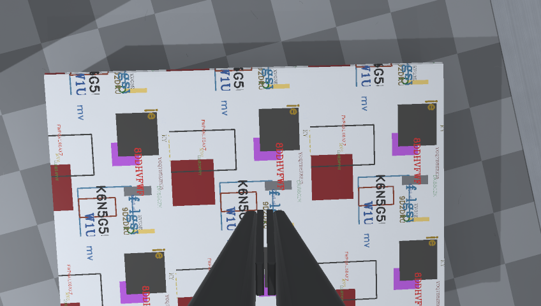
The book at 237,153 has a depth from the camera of 0.206 m.
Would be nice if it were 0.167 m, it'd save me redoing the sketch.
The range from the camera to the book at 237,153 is 0.206 m.
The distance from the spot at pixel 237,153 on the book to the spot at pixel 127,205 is 0.066 m.
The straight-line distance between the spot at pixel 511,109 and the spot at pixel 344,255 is 0.14 m.
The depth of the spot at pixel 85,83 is 0.2 m.
